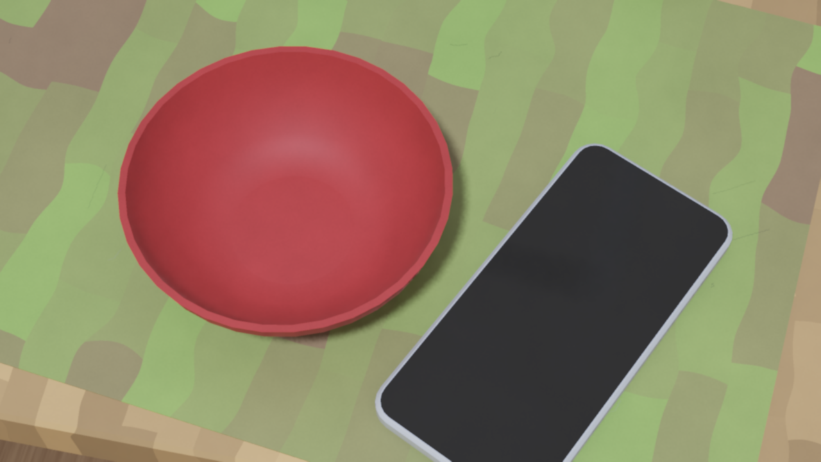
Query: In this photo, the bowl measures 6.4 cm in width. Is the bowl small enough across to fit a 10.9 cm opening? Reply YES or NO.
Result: YES
